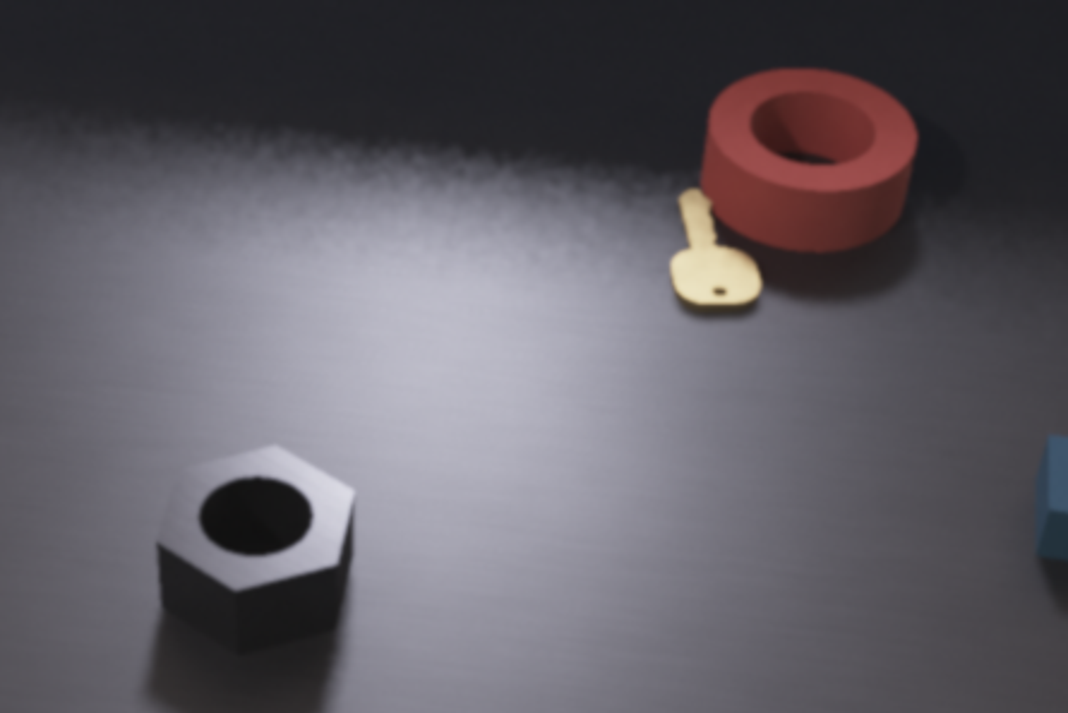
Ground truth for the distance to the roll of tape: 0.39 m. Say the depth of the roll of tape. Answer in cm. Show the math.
Distance ≈ 39.0 cm (your figure)
No estimate is needed, so the answer is 39.0 cm.
